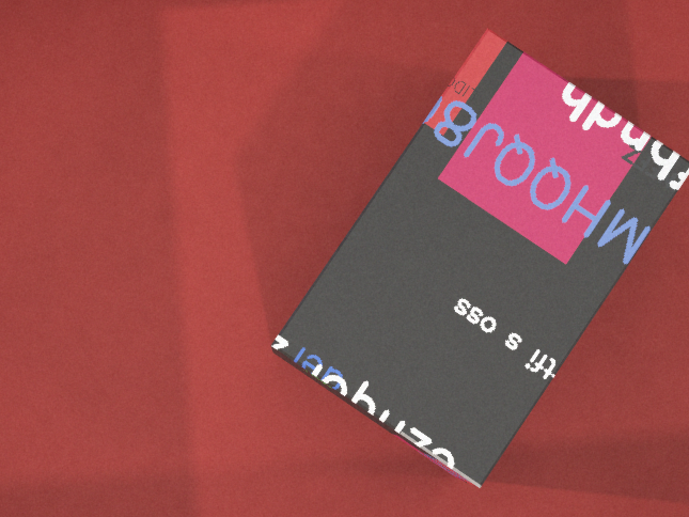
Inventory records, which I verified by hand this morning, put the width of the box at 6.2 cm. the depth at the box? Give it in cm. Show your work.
True span ≈ 6.2 cm (as stated)
Edge pixels: (377, 189), (586, 328)
Apparent span = √((586 − 377)² + (328 − 189)²) = 251 px
Focal length ≈ 1450 px
Depth = focal length × true span ÷ apparent span = 1450 × 6.2 ÷ 251 = 35.8 cm
